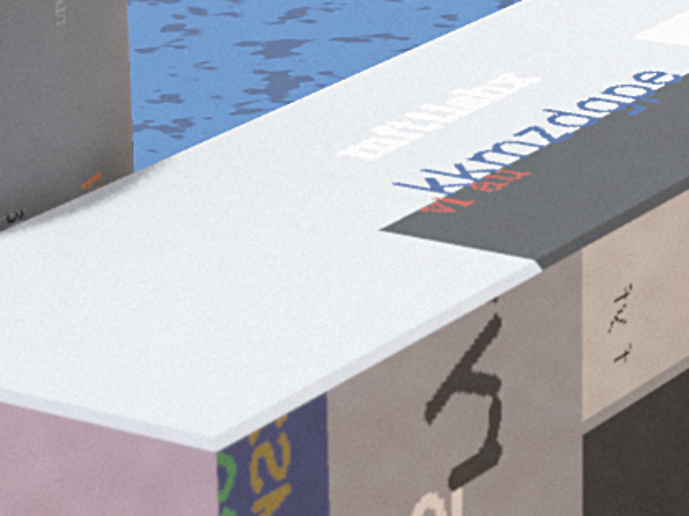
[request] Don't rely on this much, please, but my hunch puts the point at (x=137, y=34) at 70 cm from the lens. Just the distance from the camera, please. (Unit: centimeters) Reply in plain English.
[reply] Roughly 55.5 cm.
